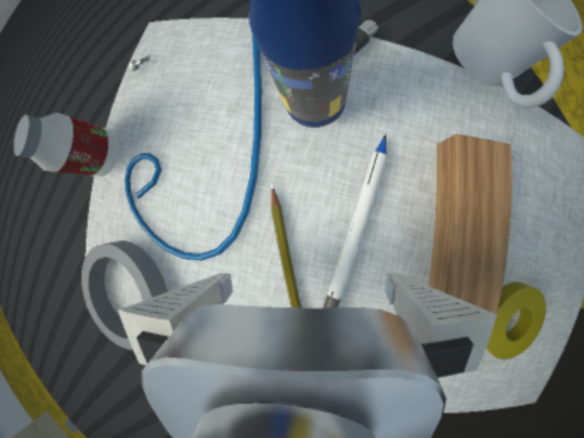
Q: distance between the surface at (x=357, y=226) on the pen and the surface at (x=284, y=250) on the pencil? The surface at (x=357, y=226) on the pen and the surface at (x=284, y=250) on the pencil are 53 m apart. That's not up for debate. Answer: About 53 mm, going by the photo. Is 53 m a typo?
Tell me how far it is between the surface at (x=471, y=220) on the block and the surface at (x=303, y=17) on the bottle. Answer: ~149 mm
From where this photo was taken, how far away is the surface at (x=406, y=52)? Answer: ~170 mm
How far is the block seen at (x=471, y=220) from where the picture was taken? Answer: ~139 mm
